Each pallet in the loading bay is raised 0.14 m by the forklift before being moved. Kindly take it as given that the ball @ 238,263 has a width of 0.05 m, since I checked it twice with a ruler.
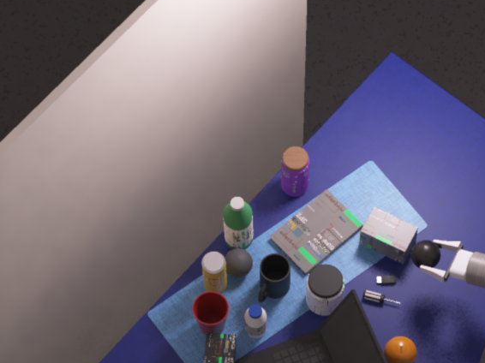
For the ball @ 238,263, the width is 0.05 m.
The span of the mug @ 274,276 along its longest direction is 0.09 m.
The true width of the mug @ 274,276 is 0.06 m.
